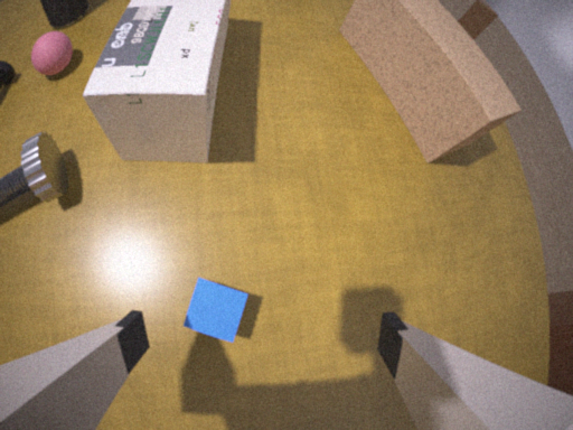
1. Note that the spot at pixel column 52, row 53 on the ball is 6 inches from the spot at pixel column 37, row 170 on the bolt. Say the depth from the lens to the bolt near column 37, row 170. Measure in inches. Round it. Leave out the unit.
6
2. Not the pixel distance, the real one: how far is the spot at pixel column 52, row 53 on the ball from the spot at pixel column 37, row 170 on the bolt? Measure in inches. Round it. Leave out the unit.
6
